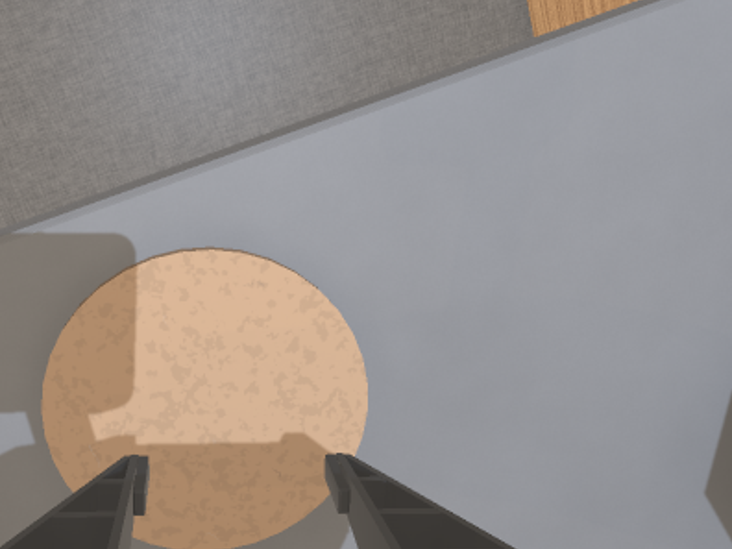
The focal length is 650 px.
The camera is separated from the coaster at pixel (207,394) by 0.17 m.
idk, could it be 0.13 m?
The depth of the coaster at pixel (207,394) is 0.17 m.
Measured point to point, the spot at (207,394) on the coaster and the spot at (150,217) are 0.05 m apart.
